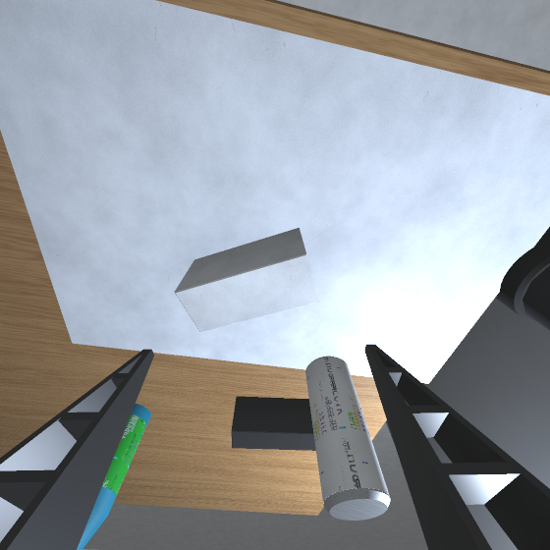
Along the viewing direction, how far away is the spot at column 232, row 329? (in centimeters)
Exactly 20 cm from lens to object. 20 cm
